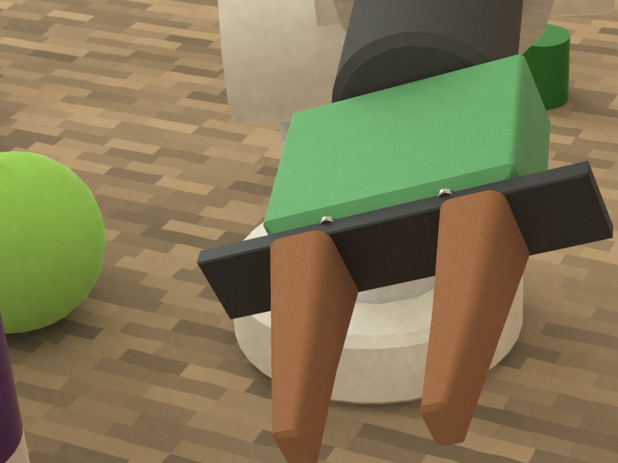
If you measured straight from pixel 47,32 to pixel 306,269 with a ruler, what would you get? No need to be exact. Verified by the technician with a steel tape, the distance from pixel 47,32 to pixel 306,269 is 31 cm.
31 cm
